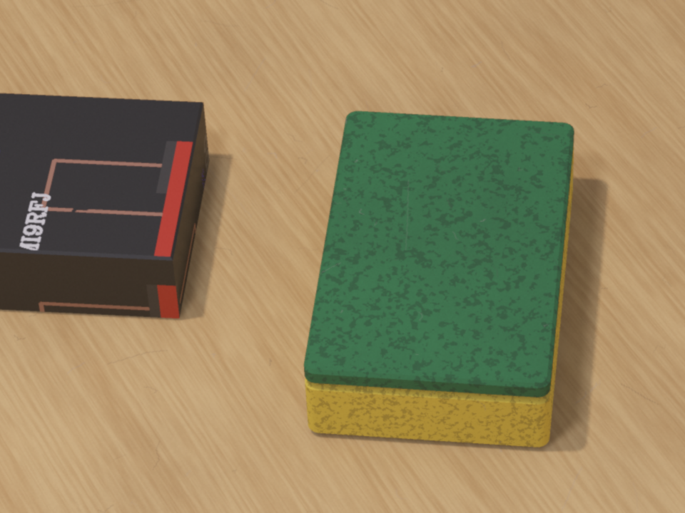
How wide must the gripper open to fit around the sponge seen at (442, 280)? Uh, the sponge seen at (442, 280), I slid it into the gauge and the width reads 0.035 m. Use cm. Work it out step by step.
Real size: about 3.5 cm (given)
Answer: 3.5 cm
